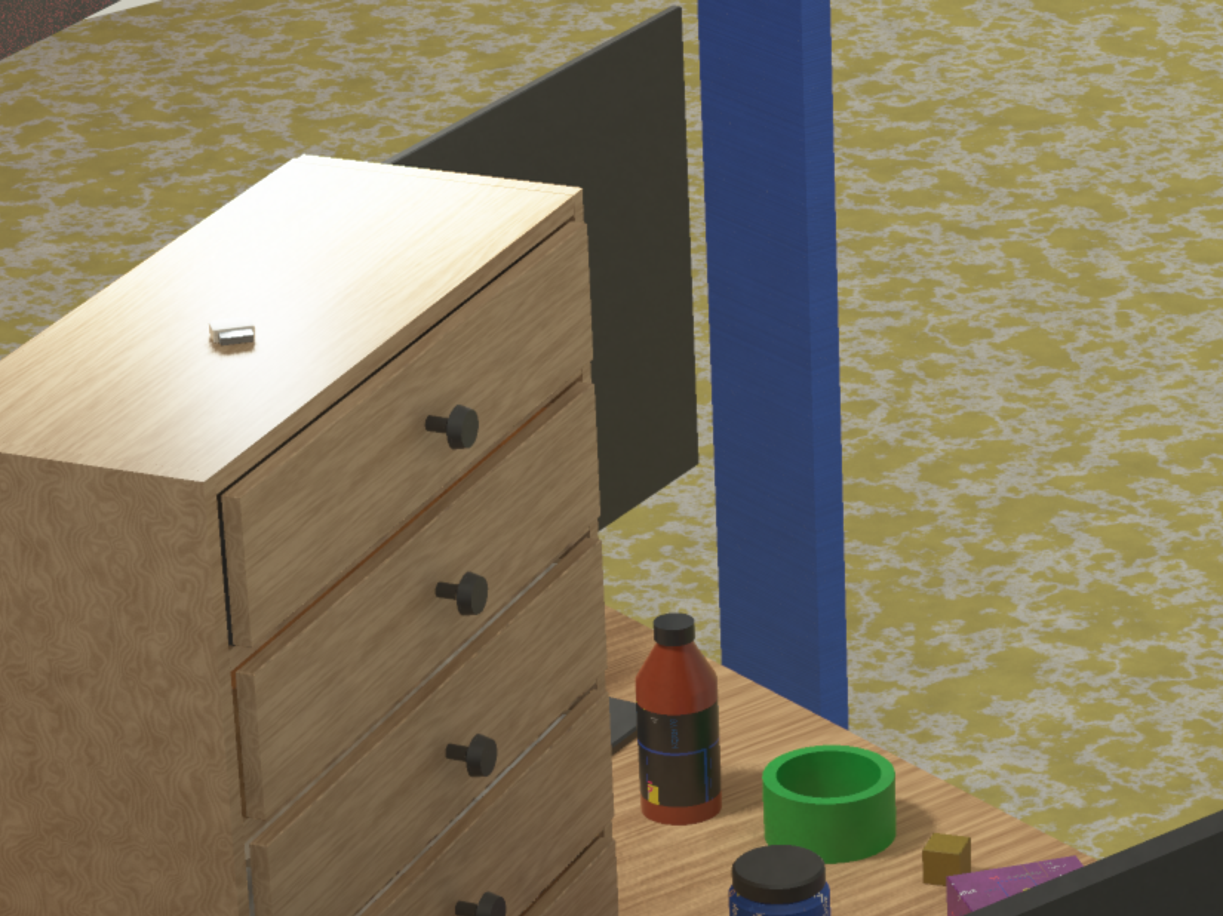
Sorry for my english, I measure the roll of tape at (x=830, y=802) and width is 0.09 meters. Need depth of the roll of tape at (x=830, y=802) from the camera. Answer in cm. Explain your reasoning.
Actual span = 9.0 cm (your figure)
Edge pixels: (764, 806), (895, 802)
Span in the image = sqrt((895 - 764)^2 + (806 - 802)^2) = 131 px
Focal length: about 5180 px
Distance from the camera = focal length * actual span / span in the image = 5180 * 9.0 / 131 = 355.9 cm
